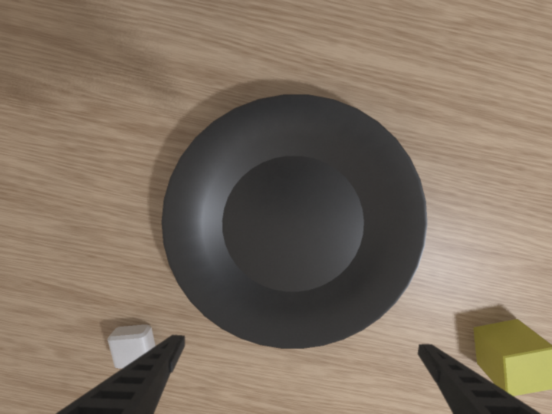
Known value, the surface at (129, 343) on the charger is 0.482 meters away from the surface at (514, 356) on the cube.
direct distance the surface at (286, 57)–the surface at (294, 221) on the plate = 0.195 meters
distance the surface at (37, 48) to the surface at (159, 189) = 0.208 meters
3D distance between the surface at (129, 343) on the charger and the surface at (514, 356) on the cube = 0.482 meters
